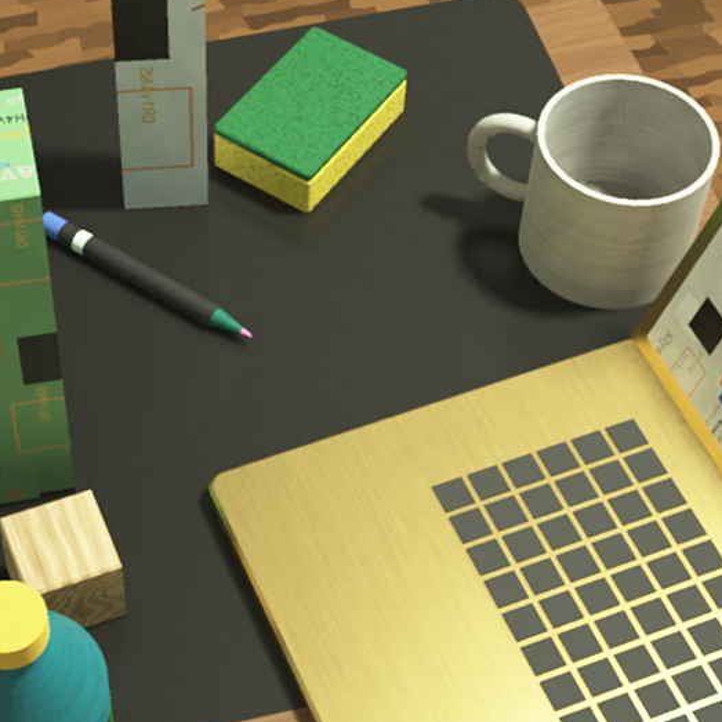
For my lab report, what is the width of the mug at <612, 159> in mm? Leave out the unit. 110
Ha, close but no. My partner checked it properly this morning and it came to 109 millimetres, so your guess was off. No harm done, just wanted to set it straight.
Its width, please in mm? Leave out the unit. 109
